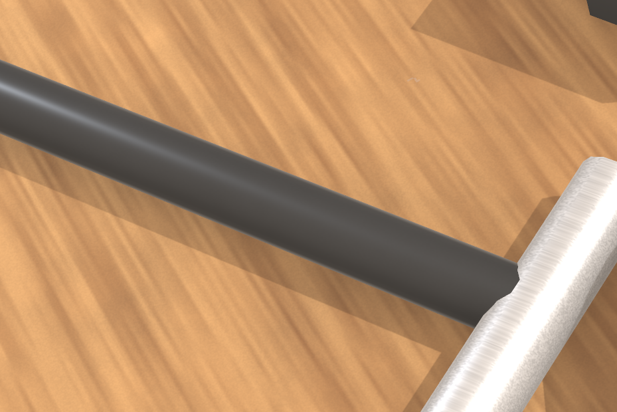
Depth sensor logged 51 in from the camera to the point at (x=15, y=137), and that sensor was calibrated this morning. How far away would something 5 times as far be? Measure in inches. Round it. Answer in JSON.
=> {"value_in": 255}
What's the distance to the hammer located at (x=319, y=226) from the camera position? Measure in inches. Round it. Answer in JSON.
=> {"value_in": 47}
